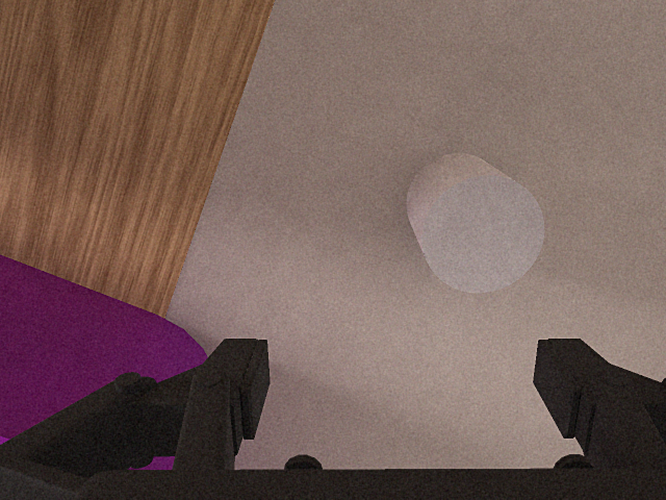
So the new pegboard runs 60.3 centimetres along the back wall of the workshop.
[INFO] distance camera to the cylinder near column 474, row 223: 14.5 centimetres.
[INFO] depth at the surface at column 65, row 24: 16.8 centimetres.
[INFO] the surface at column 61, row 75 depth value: 17.3 centimetres.
